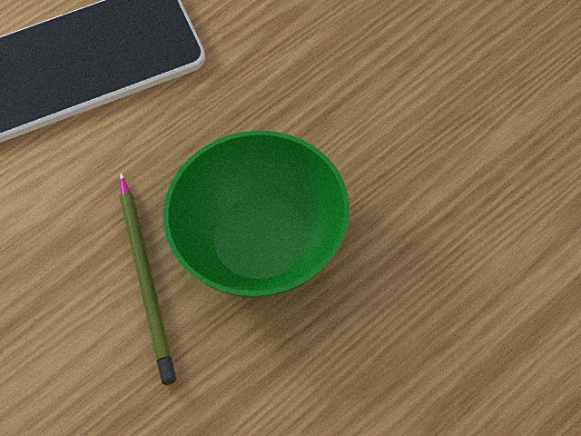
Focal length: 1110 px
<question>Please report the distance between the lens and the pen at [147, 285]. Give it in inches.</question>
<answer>25</answer>
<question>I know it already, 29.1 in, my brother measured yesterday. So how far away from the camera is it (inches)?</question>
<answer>29.1</answer>
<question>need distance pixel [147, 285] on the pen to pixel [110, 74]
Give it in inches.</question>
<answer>6.9</answer>
